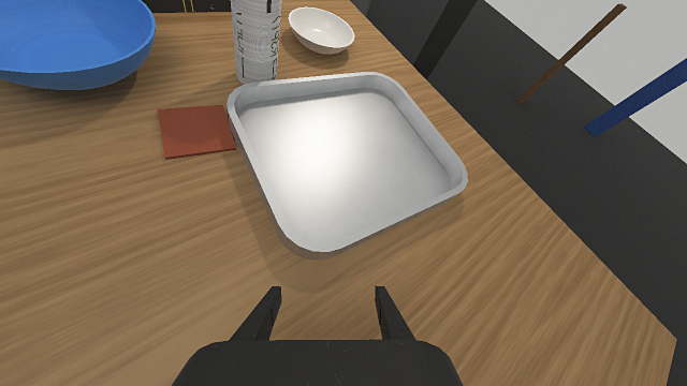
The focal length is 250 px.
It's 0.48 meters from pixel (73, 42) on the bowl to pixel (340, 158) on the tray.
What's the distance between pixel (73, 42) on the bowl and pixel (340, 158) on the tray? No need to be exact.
0.48 meters
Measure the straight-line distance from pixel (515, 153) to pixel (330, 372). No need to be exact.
Approx. 3.21 meters
